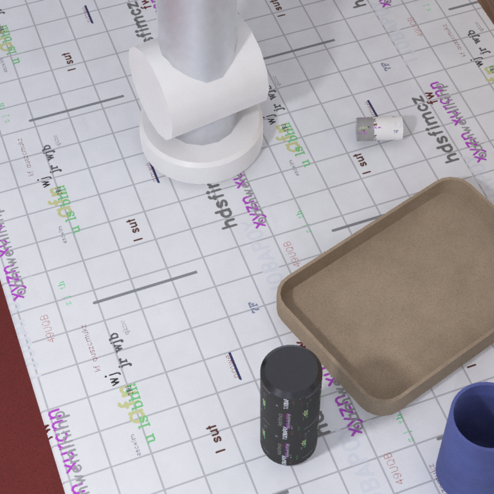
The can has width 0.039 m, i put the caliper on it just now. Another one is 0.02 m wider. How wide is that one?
0.059 m
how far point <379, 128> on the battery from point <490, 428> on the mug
0.287 m
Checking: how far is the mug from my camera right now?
0.854 m
